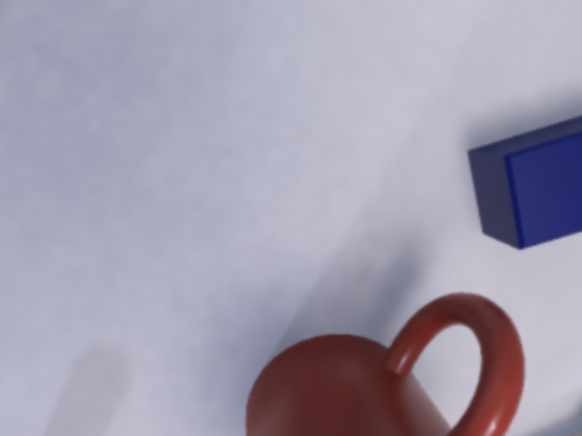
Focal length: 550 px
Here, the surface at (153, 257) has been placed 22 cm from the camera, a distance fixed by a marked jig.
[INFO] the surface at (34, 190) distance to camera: 21 cm
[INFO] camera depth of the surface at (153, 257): 22 cm
